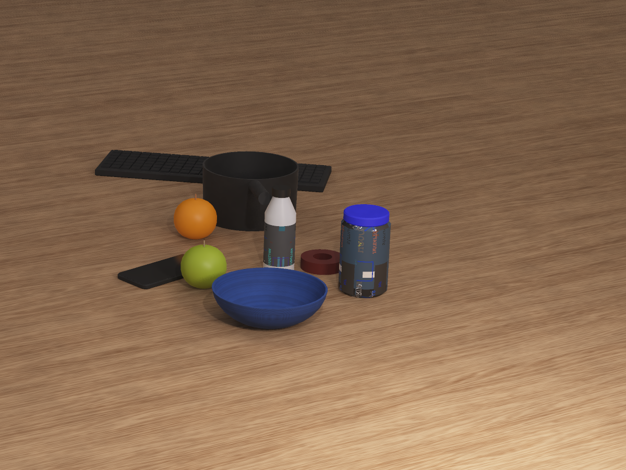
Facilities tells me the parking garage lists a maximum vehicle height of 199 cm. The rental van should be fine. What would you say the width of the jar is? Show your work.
Depth ≈ 287.4 cm
Edge pixels: (340, 250), (388, 252)
Apparent span = √((388 − 340)² + (252 − 250)²) = 48 px
Focal length ≈ 1820 px
Real span = depth × apparent span ÷ focal length = 287.4 × 48 ÷ 1820 = 7.6 cm
